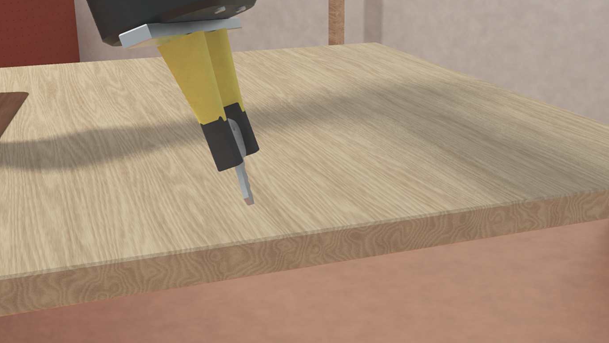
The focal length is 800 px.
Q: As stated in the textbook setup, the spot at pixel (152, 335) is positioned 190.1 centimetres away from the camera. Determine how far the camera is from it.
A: The camera is 190.1 centimetres from the spot at pixel (152, 335).
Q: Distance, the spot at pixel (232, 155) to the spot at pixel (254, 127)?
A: It comes to 47.7 centimetres.
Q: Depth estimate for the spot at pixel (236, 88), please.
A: The camera is 35.3 centimetres from the spot at pixel (236, 88).
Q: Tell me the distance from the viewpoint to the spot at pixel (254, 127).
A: Depth: 80.2 centimetres.
